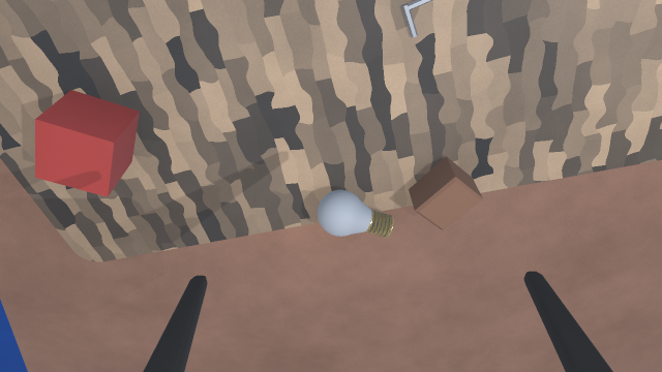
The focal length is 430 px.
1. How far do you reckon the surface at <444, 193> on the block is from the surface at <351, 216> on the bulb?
2 in
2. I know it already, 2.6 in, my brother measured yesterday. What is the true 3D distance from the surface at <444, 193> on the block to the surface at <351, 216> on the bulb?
2.6 in
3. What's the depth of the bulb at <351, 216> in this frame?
11.8 in
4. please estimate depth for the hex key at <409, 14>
9.8 in
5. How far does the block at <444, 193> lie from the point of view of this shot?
11.5 in
